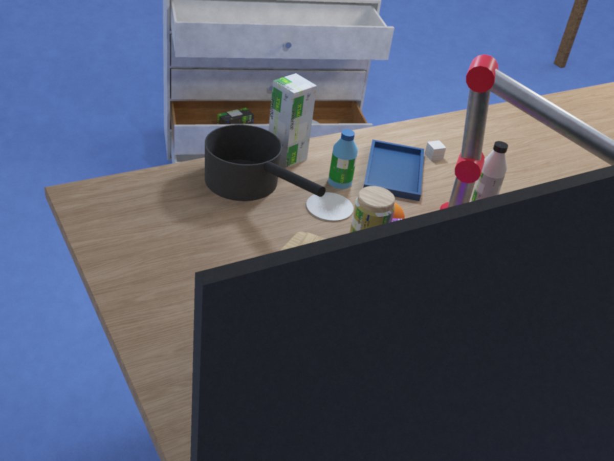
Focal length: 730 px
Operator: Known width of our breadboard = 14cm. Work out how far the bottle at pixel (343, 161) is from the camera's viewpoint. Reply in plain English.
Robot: Looks like 164cm.
